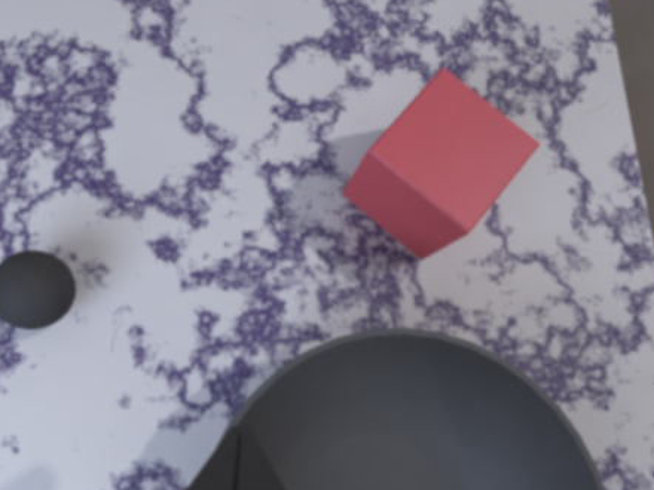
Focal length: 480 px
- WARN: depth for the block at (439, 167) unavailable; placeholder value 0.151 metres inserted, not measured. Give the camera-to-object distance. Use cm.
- Around 23.3 cm.
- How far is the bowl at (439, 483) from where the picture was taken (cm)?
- Close to 25.2 cm.
